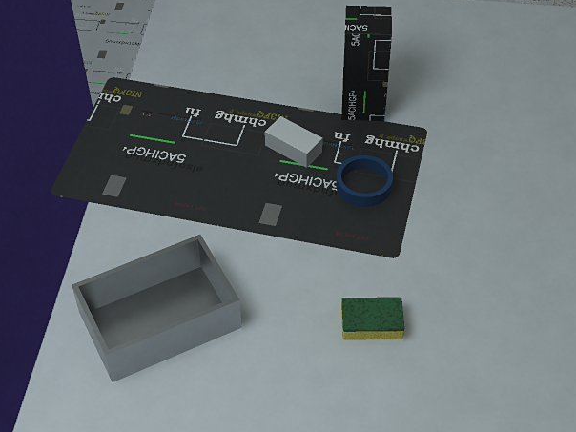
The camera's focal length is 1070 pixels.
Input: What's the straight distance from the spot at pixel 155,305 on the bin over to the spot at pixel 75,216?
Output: Around 84cm, point to point.
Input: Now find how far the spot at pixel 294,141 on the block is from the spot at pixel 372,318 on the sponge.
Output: It's about 37cm.
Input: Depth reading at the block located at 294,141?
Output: About 178cm from the camera.
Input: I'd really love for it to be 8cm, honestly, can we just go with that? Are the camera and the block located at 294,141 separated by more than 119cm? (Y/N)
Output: Y.
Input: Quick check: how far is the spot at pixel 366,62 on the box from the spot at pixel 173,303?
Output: Around 51cm, point to point.
